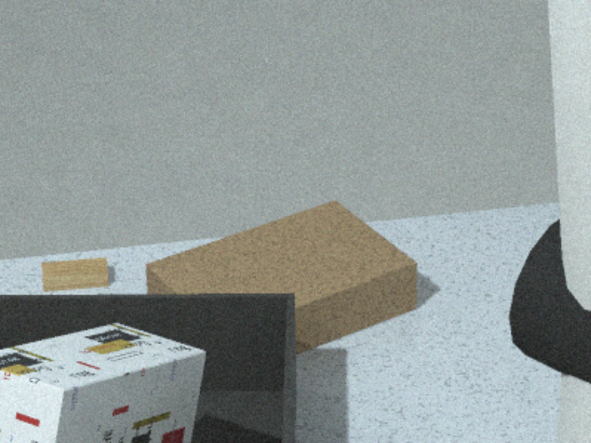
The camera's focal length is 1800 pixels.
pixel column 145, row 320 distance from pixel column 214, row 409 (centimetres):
7.1
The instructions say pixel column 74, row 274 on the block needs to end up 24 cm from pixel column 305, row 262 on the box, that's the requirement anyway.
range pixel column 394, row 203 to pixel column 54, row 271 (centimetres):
153.5
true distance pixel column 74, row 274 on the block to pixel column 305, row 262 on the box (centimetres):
16.6
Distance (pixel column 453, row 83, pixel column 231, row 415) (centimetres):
203.2
